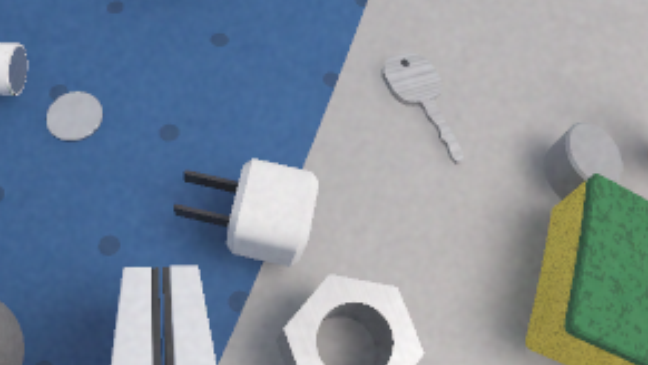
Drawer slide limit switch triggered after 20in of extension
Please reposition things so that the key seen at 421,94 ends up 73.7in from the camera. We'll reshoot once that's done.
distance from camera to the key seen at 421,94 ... 9.4in
